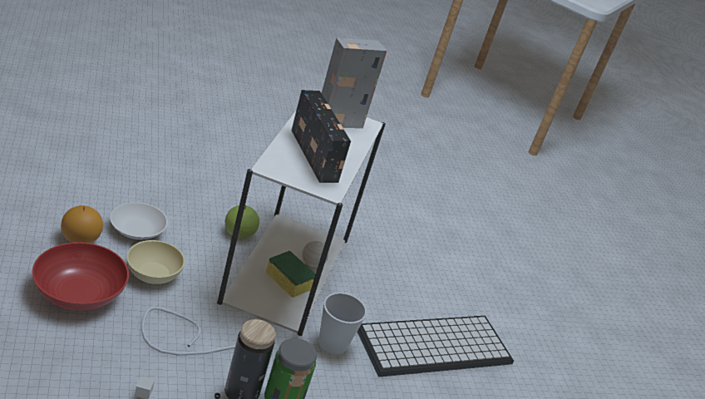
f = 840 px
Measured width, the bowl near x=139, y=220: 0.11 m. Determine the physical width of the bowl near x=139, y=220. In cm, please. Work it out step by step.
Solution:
Real size ≈ 11.0 cm (as stated)
No estimate is needed, so the answer is 11.0 cm.
